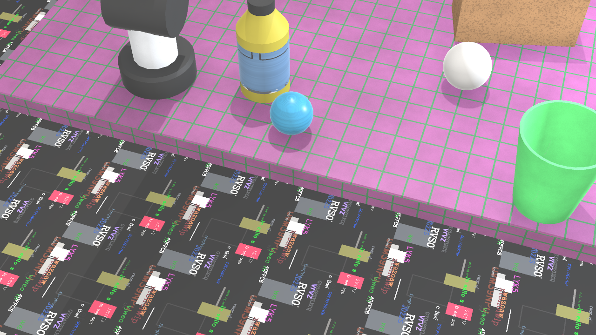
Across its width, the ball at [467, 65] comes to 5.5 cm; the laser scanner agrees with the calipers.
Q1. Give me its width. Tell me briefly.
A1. 5.5 cm wide.

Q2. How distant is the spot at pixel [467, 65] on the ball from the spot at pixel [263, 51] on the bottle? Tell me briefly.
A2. It comes to 23.5 cm.

